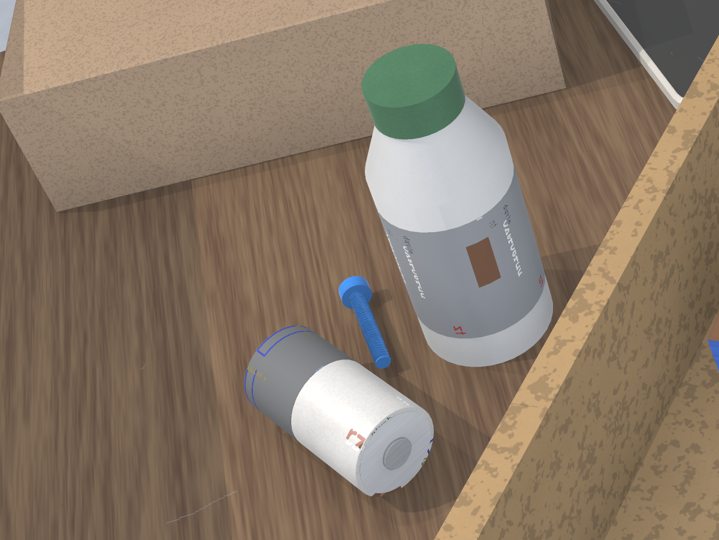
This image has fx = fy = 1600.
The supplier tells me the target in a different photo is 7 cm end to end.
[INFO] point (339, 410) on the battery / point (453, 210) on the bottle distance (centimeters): 7
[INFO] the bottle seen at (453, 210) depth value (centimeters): 50
